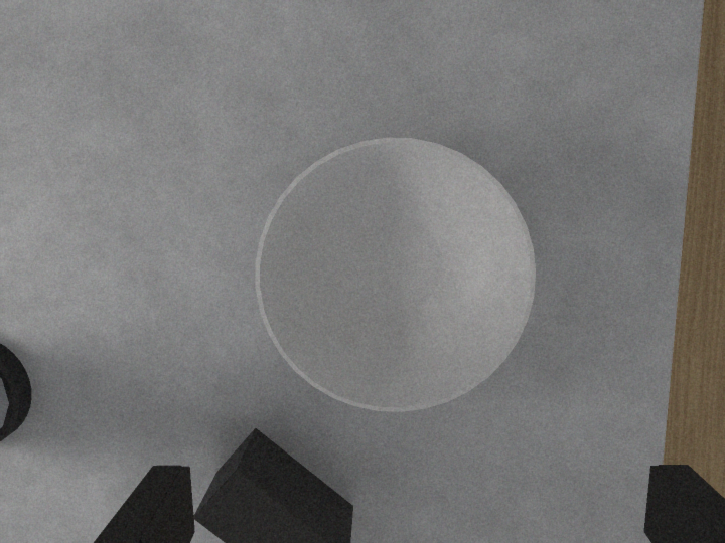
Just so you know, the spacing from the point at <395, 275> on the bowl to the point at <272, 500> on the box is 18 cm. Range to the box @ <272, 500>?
41.7 cm

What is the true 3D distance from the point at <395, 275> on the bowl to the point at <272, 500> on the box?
18 cm

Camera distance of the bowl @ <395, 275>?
44.9 cm

